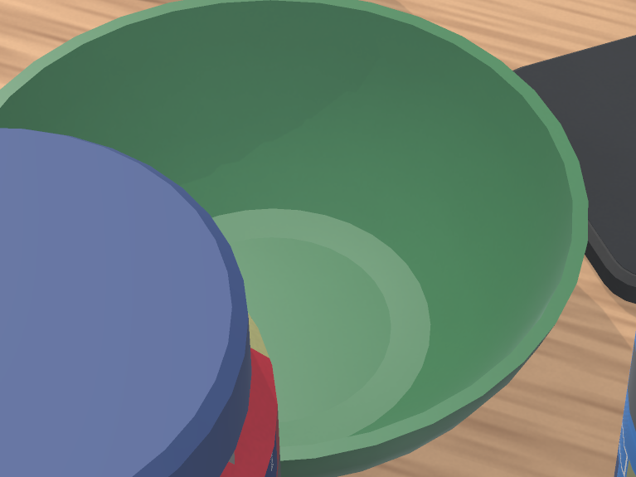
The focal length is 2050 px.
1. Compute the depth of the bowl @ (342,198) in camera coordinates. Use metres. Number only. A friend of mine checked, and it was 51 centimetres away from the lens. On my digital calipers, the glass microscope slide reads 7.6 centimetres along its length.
0.51
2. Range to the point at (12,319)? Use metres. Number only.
0.301
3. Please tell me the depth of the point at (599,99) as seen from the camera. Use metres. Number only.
0.532
